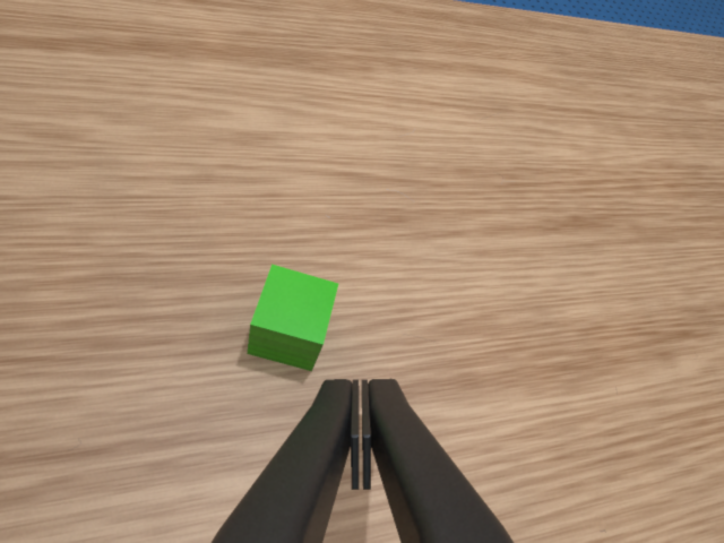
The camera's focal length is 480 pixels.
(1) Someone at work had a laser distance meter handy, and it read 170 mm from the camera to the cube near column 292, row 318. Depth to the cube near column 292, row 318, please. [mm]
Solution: Depth: 170 mm.
